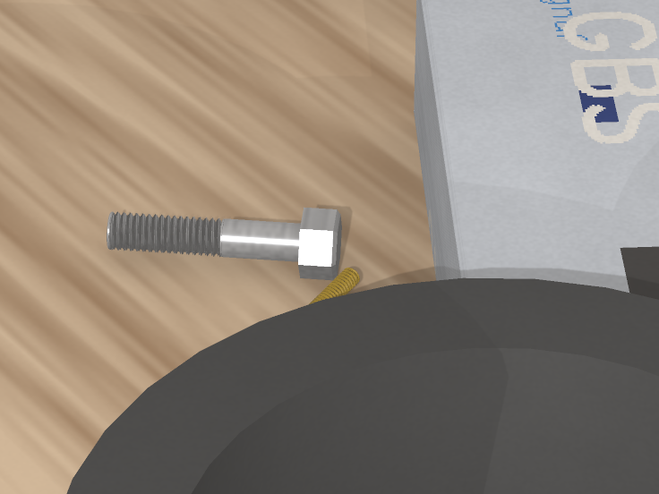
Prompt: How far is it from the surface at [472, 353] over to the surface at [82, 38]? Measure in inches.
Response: ~6.3 inches

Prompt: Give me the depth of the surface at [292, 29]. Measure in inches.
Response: ~19.7 inches

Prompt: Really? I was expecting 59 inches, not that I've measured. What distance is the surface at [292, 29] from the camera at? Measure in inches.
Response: ~19.7 inches

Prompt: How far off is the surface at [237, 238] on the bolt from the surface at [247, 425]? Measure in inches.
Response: ~3.9 inches

